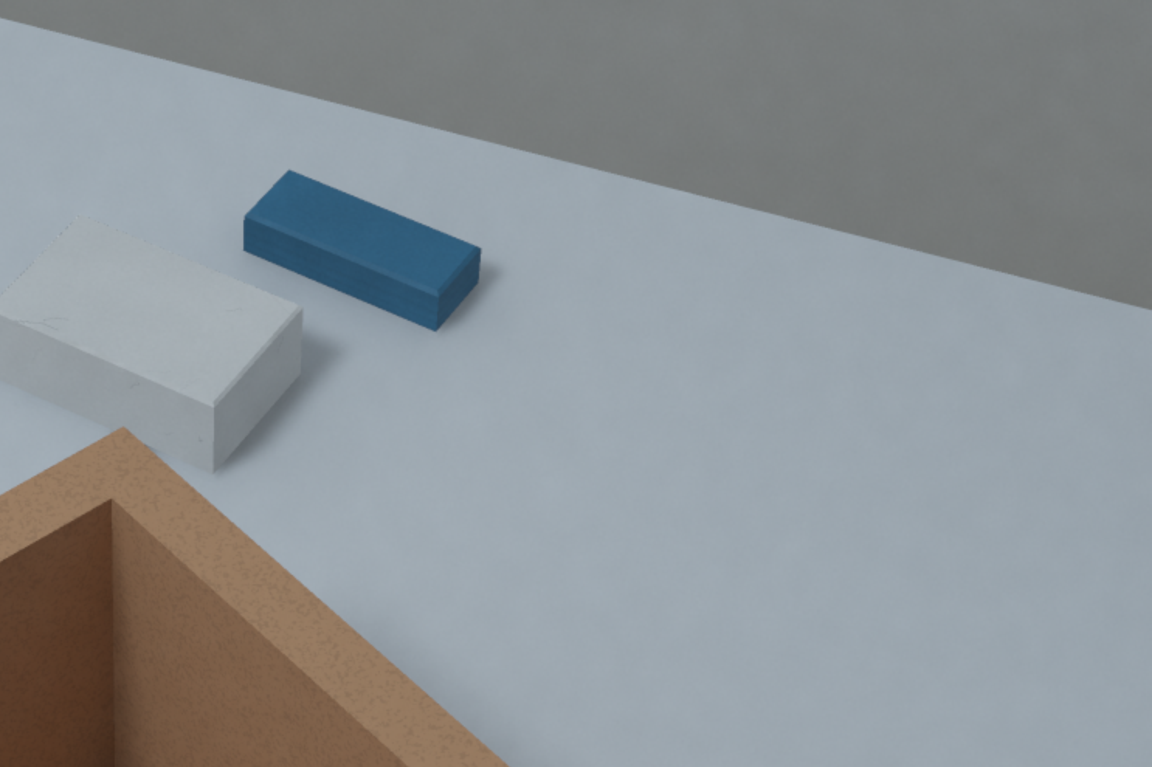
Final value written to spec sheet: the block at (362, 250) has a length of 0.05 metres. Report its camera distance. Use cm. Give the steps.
Real span = 5.0 cm (your figure)
Edge pixels: (255, 205), (467, 293)
Apparent span = √((467 - 255)² + (293 - 205)²) = 230 px
Focal length ≈ 3270 px
Depth = focal length · real span / apparent span = 3270 · 5.0 / 230 = 71.1 cm
